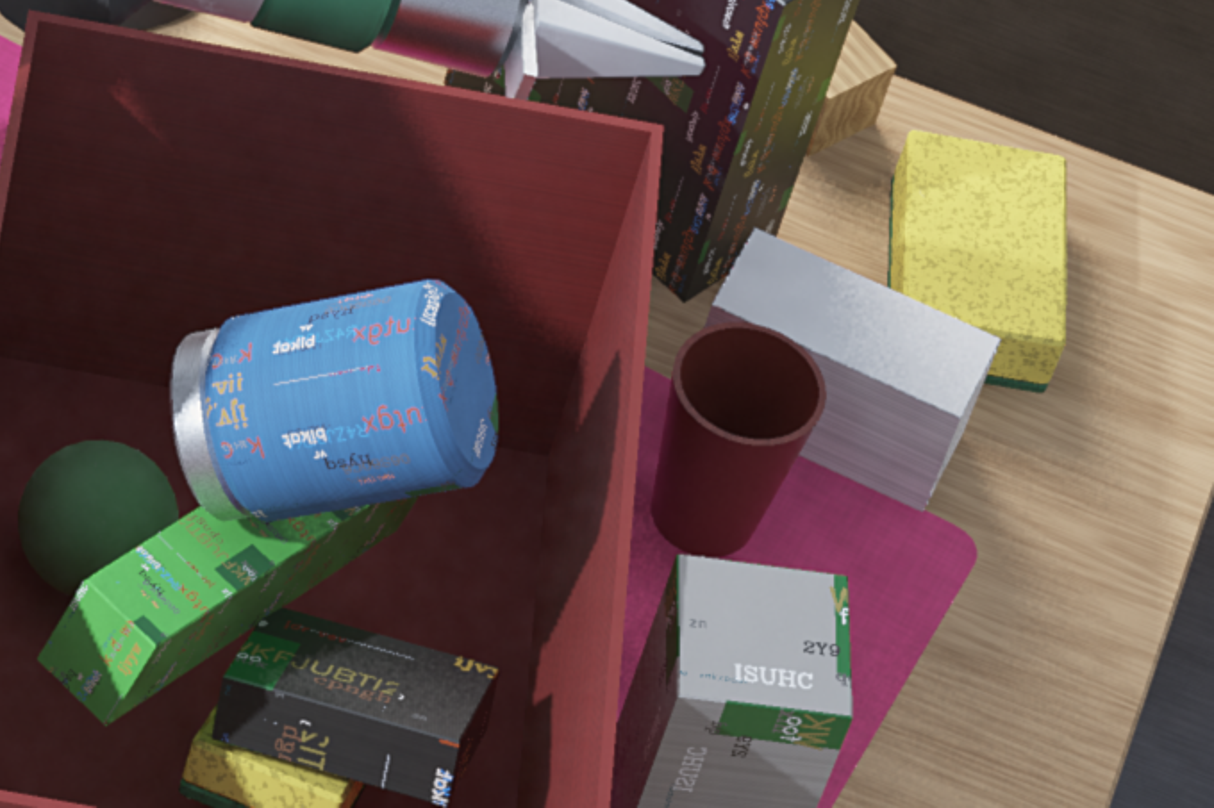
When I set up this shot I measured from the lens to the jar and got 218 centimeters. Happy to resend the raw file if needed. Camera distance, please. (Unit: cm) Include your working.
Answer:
Depth = 218.0 cm (as stated)
So the depth is 218.0 cm.
